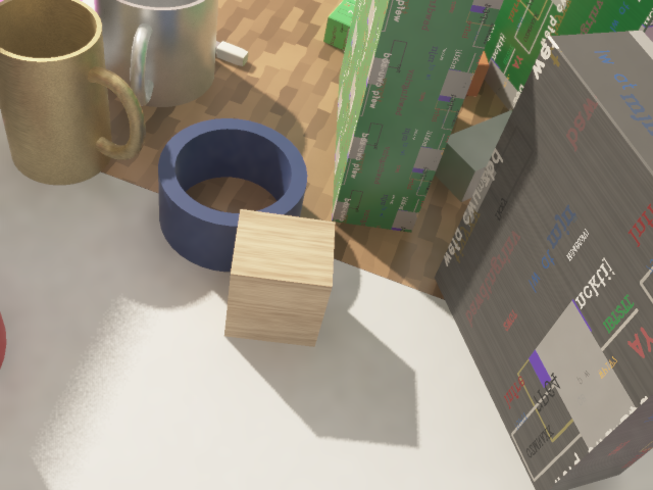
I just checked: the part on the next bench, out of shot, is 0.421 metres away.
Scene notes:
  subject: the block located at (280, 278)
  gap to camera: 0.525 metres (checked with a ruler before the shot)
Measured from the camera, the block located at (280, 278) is 0.525 metres away.
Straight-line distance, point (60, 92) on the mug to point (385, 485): 0.387 metres.
